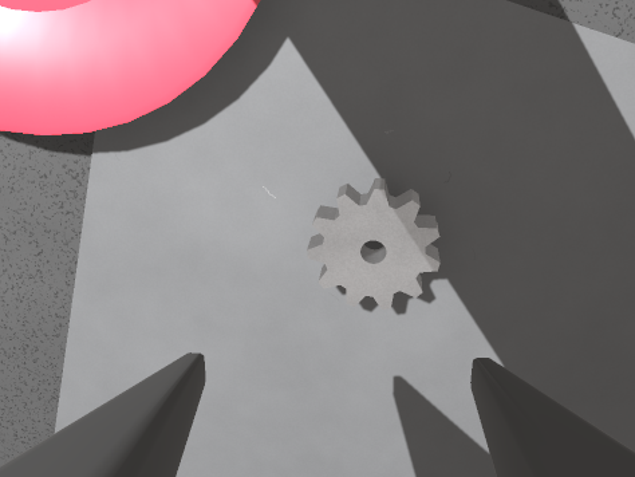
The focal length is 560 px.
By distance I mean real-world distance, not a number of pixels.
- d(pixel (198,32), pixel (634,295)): 19 cm
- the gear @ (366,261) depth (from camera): 21.1 cm
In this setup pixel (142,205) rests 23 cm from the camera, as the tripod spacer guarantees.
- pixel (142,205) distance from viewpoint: 23 cm
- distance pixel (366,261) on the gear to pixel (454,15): 9.4 cm
